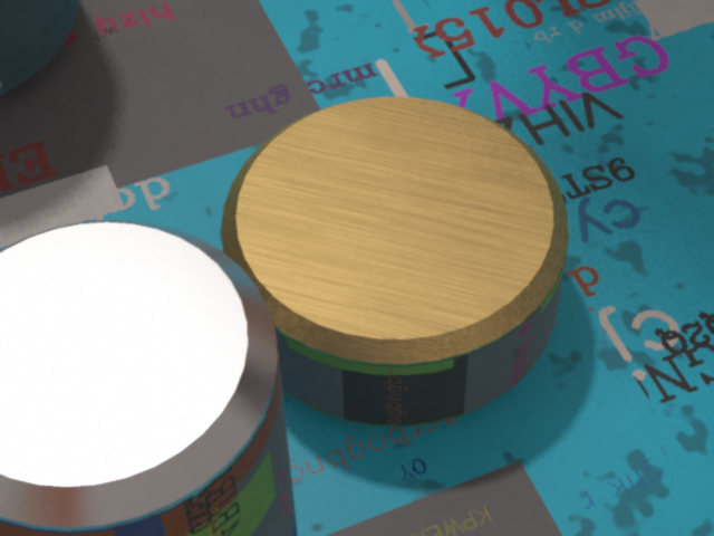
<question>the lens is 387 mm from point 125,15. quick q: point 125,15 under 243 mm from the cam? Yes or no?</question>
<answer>No.</answer>
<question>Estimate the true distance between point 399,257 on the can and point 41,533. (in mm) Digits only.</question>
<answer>140</answer>
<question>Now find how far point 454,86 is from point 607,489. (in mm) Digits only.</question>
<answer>121</answer>
